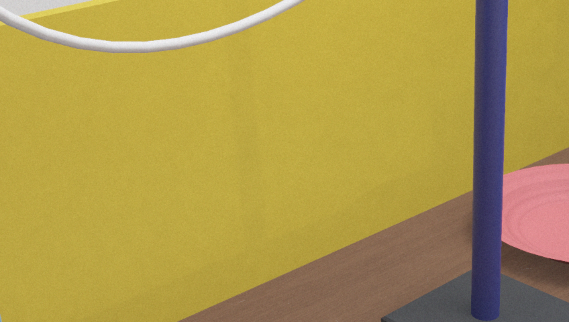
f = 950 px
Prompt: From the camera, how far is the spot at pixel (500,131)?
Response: 0.62m

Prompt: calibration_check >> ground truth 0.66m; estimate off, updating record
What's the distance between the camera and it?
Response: 0.66m

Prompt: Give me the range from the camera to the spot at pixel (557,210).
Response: 0.905m

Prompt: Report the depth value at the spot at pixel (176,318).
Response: 1.017m

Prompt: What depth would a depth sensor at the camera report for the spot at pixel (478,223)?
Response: 0.689m

